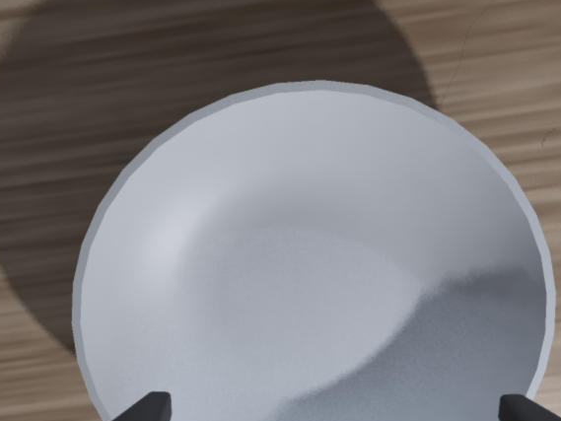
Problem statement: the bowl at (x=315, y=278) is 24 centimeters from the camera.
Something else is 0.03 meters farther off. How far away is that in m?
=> Going by the figure you gave, it's 0.27 meters.
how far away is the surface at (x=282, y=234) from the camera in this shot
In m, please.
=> The camera sees the surface at (x=282, y=234) at a depth of 0.236 meters.
